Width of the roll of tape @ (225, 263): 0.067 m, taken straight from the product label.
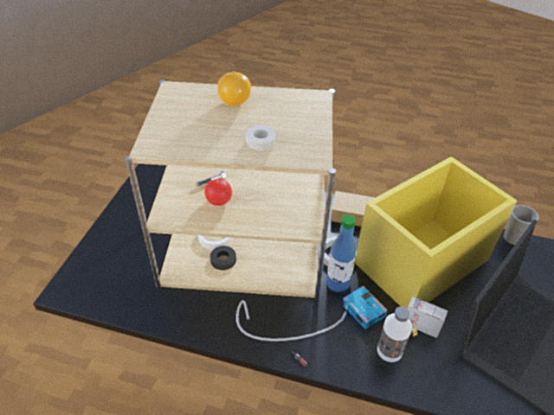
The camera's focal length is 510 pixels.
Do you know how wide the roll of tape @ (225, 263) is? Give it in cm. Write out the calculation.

True span: about 6.7 cm, as given
No estimate is needed, so the answer is 6.7 cm.
